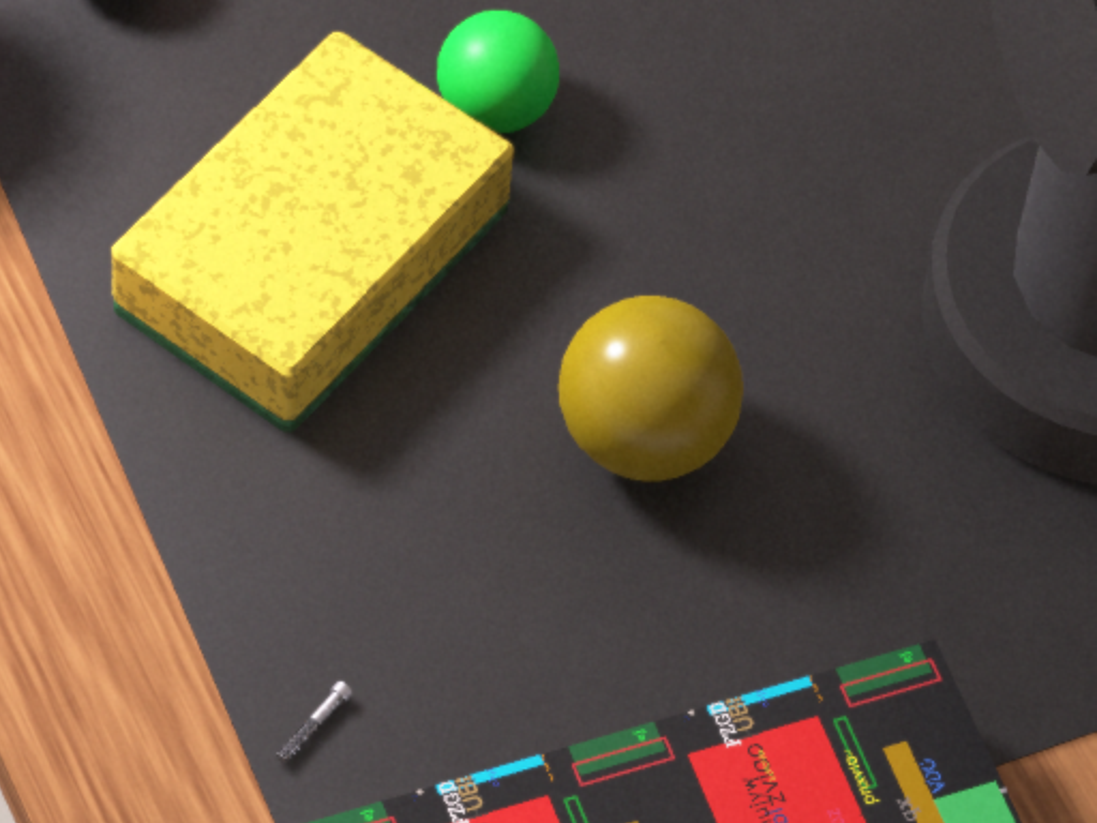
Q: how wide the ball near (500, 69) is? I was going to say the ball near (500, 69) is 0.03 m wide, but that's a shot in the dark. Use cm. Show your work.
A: Distance ≈ 155.6 cm
Edge pixels: (450, 34), (551, 102)
Span in the image = √((551 - 450)² + (102 - 34)²) = 122 px
Focal length ≈ 4820 px
Real span = distance · span in the image / focal length = 155.6 · 122 / 4820 = 3.9 cm
